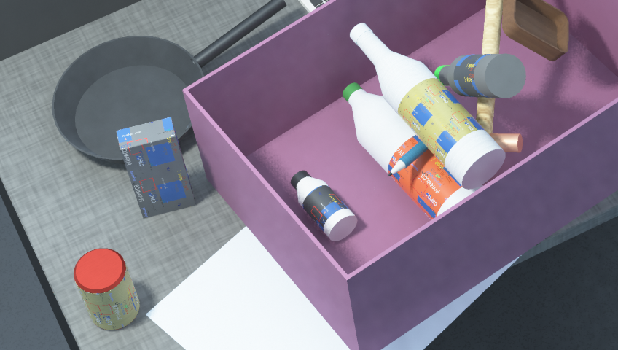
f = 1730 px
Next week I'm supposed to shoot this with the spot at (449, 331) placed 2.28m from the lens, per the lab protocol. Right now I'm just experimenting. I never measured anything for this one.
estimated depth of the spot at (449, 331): 3.46m.
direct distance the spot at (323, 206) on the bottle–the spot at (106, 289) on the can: 0.34m.
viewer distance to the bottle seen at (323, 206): 2.5m.
